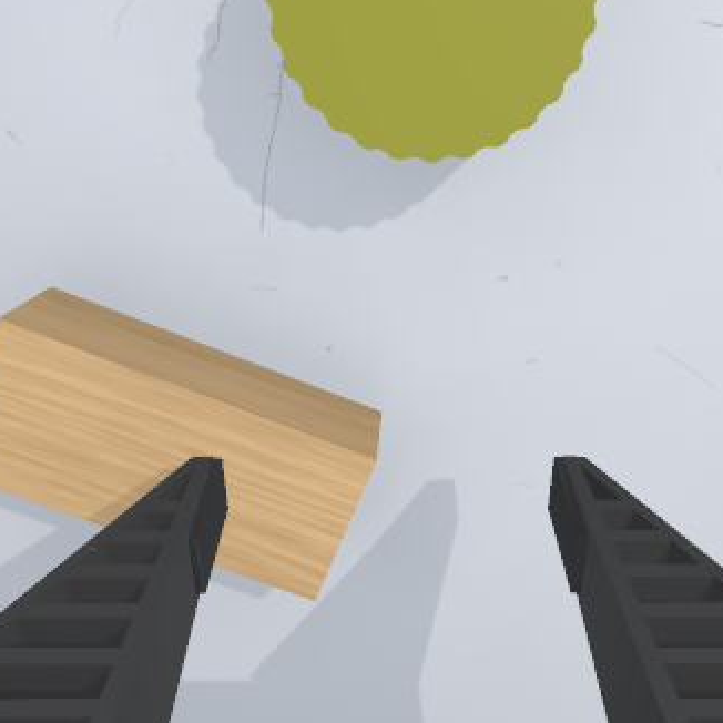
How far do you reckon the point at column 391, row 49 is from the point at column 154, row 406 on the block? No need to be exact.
Just about 8 centimeters.

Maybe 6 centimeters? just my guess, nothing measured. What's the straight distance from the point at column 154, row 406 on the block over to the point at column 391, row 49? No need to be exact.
approx 8 centimeters

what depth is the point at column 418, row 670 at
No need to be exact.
Depth: 20 centimeters.

